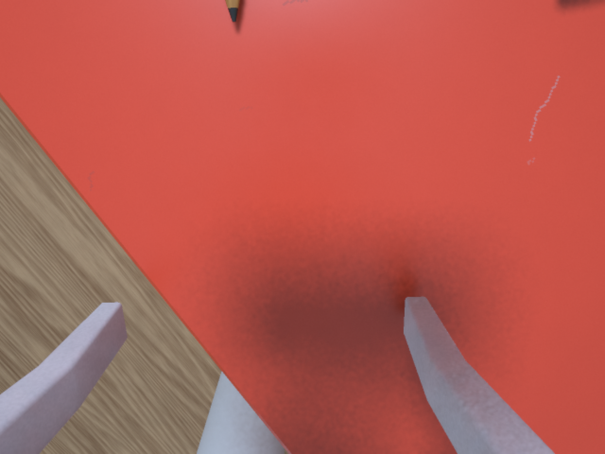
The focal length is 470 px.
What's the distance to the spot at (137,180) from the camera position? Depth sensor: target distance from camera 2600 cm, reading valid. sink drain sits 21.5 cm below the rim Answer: Roughly 13 cm. The 2600 cm figure must have the wrong number or unit.
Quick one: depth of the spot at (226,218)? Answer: 13.3 cm.
